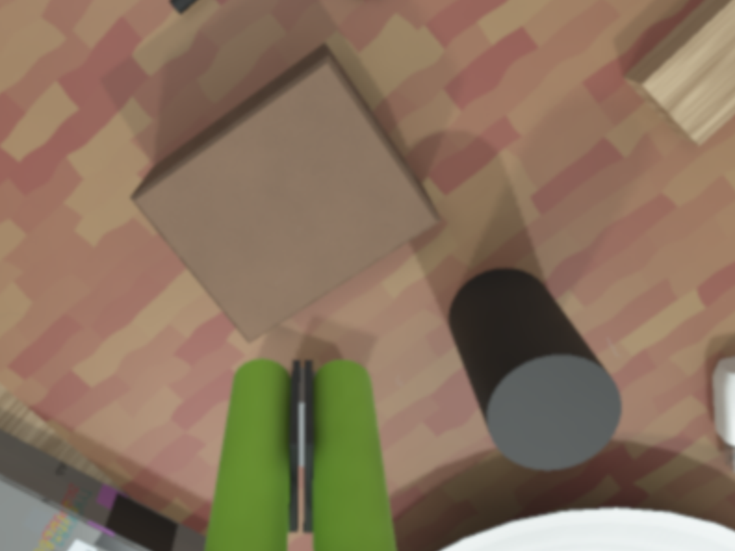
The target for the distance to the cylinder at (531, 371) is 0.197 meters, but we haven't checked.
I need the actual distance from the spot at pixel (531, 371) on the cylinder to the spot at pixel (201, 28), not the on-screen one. 0.149 meters
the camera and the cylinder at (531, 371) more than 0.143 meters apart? Yes
